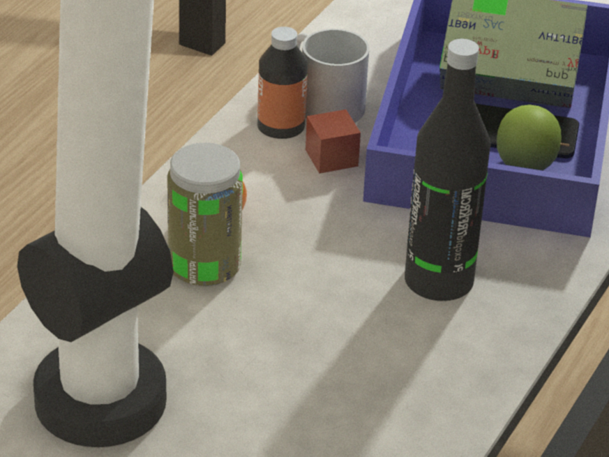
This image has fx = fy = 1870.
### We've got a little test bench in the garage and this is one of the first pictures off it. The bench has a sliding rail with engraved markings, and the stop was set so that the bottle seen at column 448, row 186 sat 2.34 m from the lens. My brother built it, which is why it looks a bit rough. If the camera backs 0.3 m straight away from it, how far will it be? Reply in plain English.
That comes to 2.64 m.

